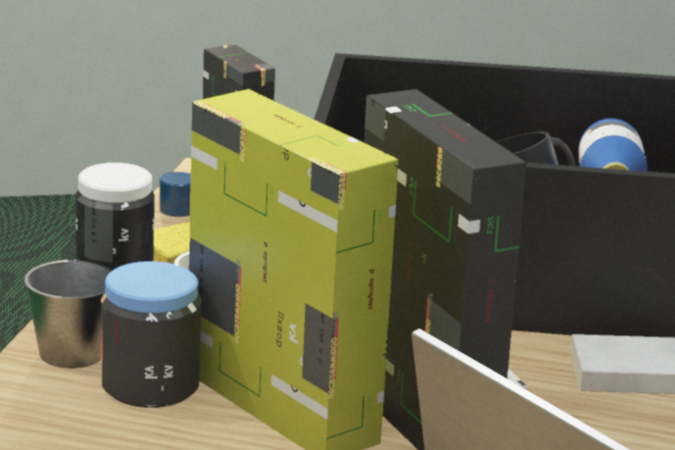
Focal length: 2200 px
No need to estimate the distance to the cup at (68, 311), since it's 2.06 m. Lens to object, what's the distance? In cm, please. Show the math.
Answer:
Depth = 206.0 cm (given)
Answer: 206.0 cm
